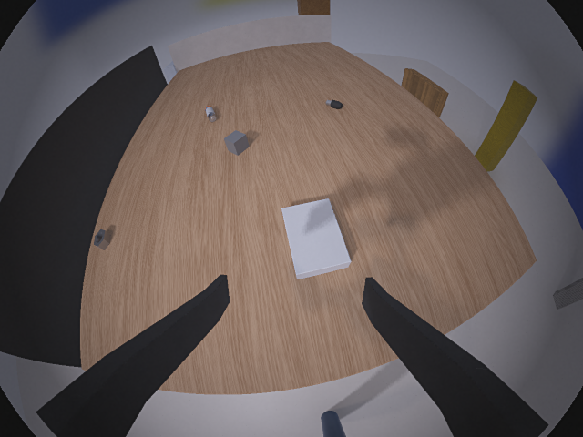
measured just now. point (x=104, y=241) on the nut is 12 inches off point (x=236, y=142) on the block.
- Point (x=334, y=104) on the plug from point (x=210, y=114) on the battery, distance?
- 11.2 inches
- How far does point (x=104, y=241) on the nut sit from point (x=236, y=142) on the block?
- 12 inches
